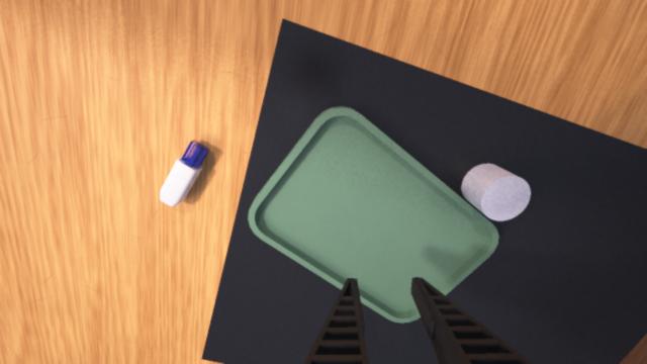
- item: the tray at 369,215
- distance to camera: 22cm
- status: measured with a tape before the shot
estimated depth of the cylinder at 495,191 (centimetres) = 19
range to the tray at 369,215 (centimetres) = 22
